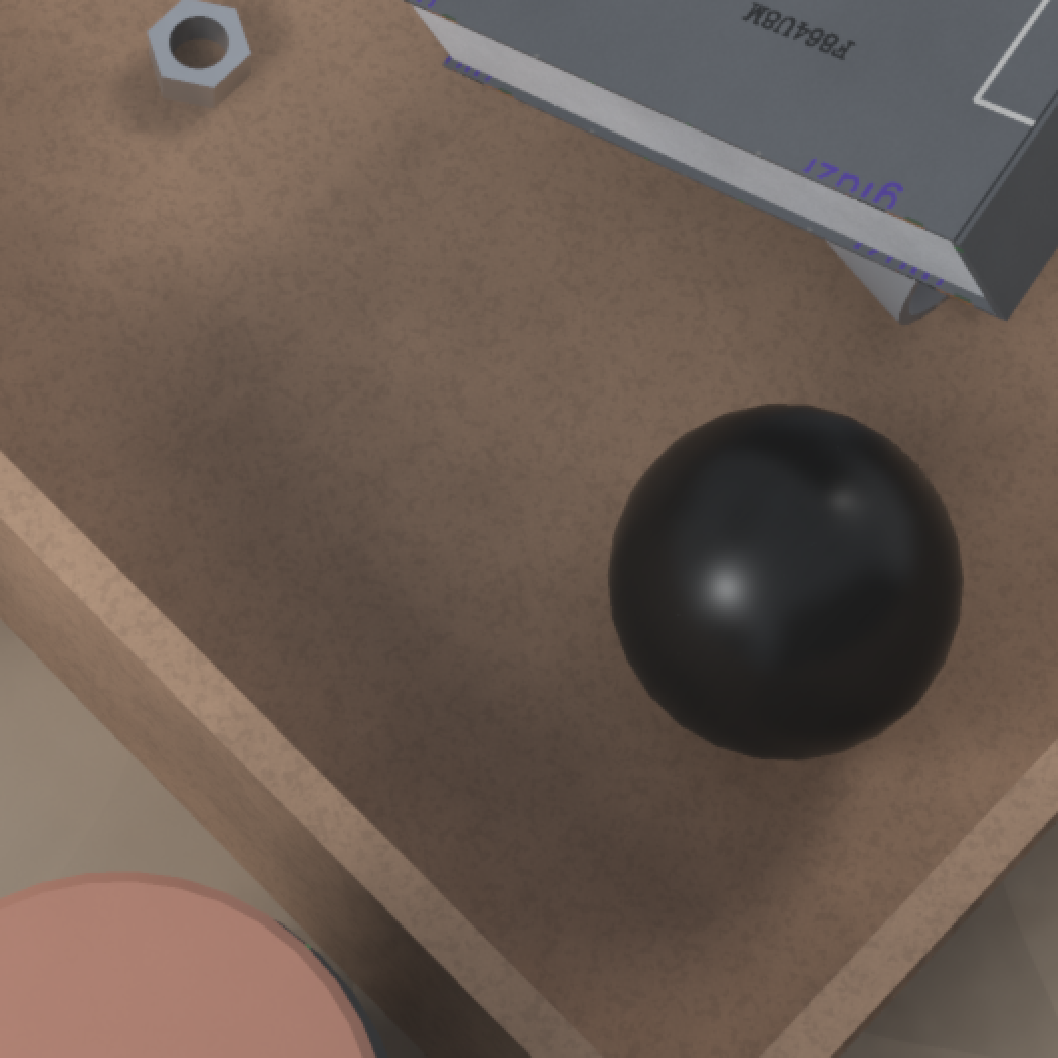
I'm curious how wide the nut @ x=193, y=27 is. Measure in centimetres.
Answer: 2 cm
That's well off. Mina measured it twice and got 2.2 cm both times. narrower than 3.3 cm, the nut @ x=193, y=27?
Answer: yep
